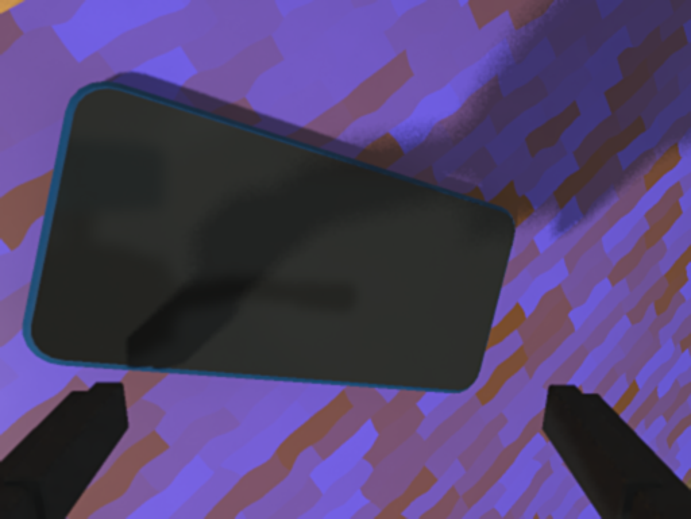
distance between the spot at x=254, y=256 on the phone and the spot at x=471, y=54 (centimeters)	10
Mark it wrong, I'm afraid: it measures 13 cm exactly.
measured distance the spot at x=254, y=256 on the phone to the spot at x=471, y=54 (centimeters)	13
